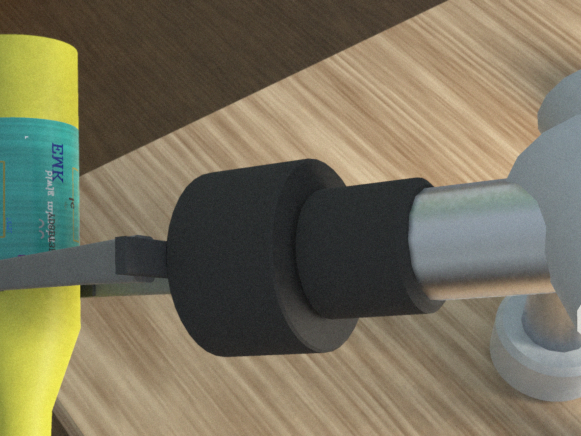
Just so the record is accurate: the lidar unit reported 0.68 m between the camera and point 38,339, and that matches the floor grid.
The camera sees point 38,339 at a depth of 0.68 m.
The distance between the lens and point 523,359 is 0.9 m.
